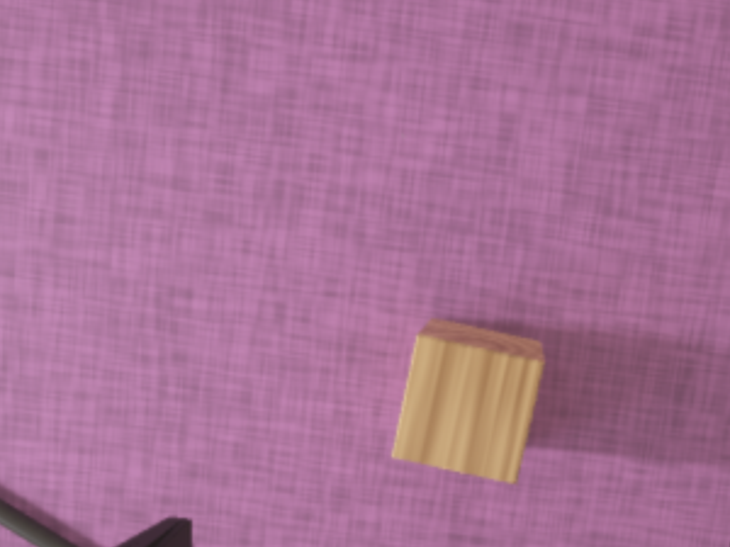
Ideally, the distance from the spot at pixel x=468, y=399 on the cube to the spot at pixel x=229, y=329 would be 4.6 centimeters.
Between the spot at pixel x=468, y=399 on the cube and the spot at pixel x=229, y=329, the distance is 10 centimeters.
